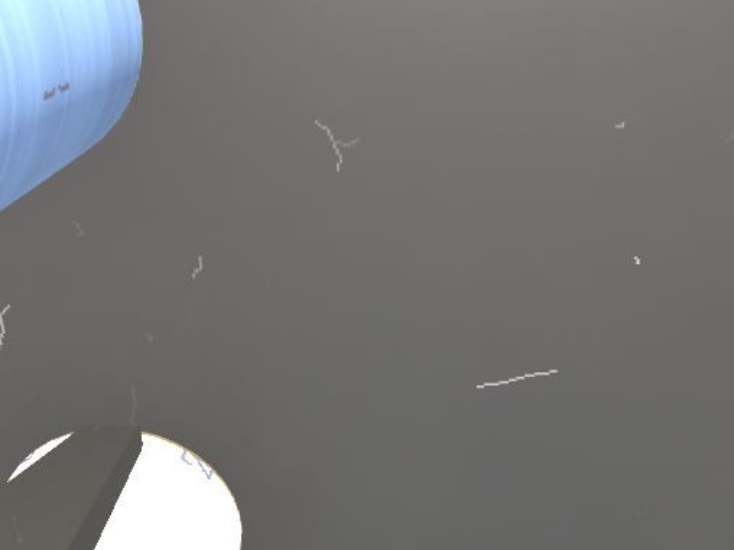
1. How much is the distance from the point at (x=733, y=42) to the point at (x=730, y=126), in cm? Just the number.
1.5
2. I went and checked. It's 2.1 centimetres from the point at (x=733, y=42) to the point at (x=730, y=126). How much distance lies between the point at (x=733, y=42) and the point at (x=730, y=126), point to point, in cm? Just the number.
2.1
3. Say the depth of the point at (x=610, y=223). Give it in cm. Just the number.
20.3
